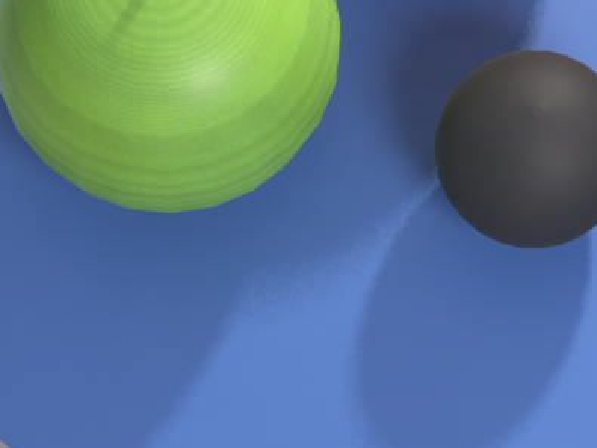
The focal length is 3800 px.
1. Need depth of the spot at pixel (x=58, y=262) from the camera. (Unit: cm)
Approx. 77.9 centimeters.
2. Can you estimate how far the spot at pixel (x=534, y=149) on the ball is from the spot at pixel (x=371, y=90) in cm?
Approx. 5.8 centimeters.
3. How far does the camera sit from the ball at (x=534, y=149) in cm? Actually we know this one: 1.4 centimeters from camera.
1.4 centimeters can't be right. It looks like about 74.5 centimeters.
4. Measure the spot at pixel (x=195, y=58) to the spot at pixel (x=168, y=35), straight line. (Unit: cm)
Approx. 0.7 centimeters.
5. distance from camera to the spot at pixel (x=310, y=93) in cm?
Approx. 74.6 centimeters.
